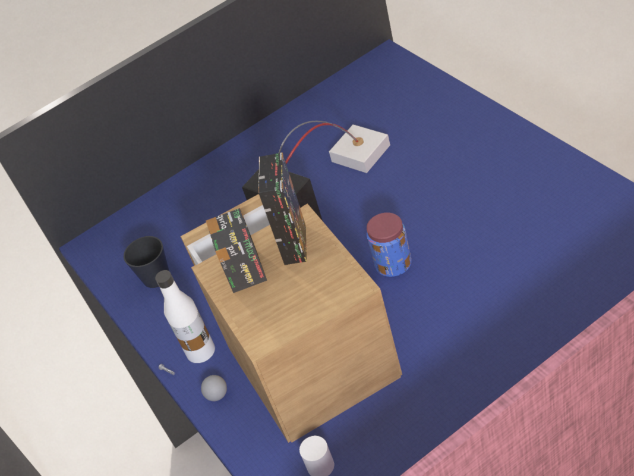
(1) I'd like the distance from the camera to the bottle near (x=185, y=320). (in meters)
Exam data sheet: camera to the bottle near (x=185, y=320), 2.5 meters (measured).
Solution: 2.5
